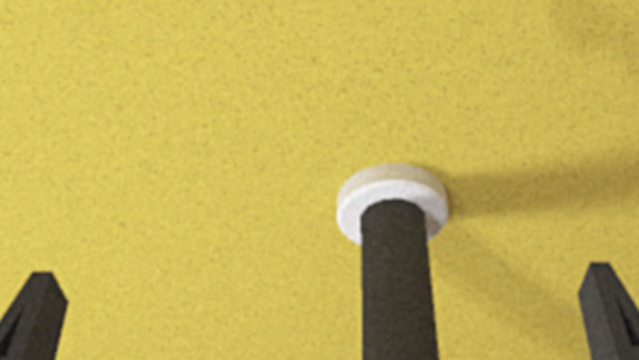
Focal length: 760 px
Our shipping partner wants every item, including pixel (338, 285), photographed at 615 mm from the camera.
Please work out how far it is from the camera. 719 mm
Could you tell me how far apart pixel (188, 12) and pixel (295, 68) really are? 81 mm
